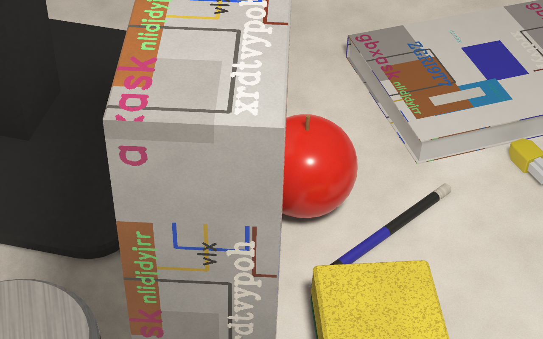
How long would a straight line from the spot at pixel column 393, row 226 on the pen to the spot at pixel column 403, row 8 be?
about 25.2 cm
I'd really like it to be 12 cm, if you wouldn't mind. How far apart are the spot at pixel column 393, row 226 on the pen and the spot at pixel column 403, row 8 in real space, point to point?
about 25.2 cm
